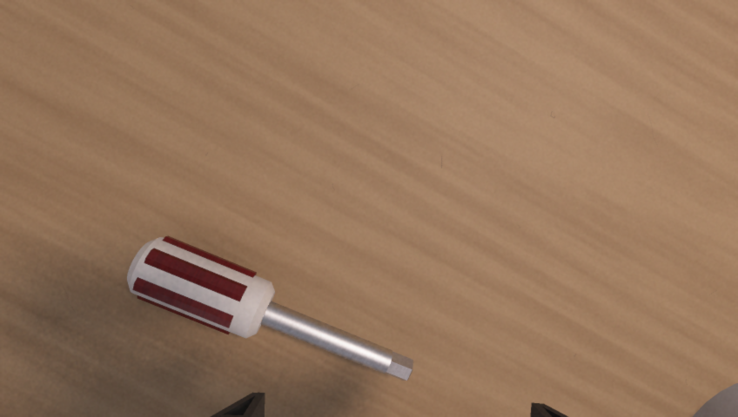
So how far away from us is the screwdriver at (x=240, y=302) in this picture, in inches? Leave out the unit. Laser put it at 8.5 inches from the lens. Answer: 8.5
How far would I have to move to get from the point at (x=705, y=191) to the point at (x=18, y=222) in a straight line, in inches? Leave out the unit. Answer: 15
